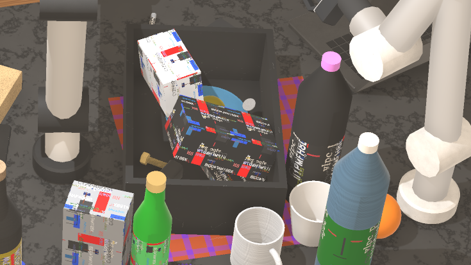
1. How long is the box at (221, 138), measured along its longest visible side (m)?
About 0.19 m
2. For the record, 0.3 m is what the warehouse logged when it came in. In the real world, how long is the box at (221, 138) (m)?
0.3 m
